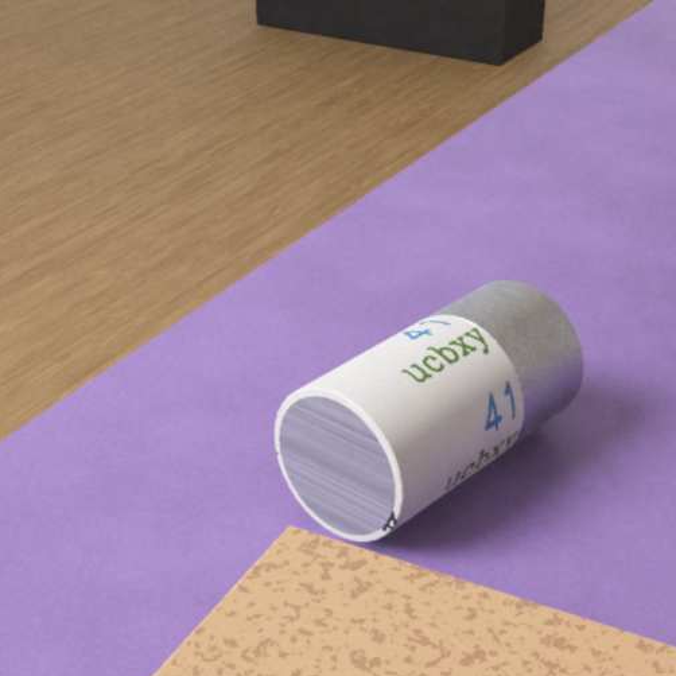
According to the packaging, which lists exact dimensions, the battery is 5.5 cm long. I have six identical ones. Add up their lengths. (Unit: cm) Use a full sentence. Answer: It works out to 33 centimetres.
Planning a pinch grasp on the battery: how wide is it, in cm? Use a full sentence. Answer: Edge to edge, the battery spans 2.5 centimetres.
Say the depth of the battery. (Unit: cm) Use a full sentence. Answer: The camera sees the battery at a depth of 20.5 centimetres.
